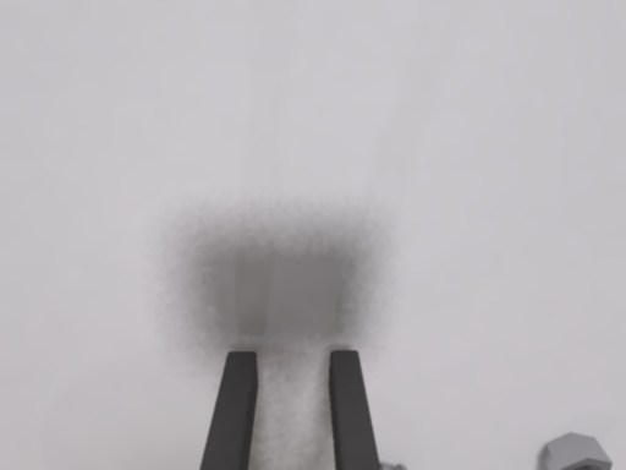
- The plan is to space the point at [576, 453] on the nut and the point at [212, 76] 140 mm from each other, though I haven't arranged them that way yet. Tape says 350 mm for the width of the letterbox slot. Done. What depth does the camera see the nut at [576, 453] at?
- 140 mm
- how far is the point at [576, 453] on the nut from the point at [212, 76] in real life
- 181 mm
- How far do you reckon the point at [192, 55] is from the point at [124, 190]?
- 39 mm
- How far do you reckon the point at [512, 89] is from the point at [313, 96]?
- 46 mm
